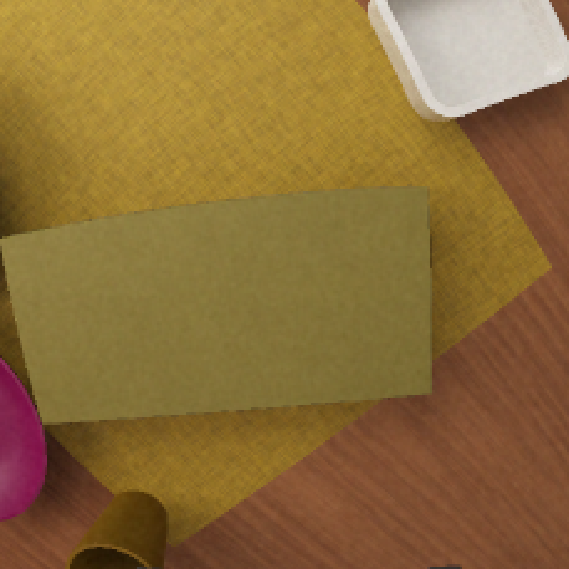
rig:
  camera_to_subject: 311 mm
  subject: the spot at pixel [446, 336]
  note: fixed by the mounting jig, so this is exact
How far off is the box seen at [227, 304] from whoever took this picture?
That's 267 mm.
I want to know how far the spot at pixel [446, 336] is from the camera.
The stated value is 311 mm.
